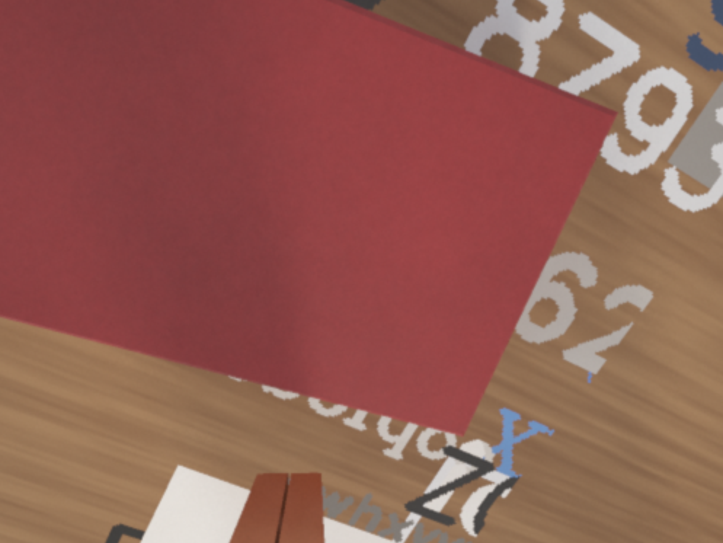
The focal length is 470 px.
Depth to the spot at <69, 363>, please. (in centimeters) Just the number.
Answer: 9.6
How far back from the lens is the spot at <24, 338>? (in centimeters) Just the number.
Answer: 9.4
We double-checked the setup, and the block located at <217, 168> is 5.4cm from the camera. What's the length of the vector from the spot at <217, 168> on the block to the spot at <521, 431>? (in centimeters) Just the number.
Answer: 8.8
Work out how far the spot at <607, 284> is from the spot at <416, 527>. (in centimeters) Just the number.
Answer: 7.1
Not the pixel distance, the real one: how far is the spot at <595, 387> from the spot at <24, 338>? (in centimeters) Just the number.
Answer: 11.9
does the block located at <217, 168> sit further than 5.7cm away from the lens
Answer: no
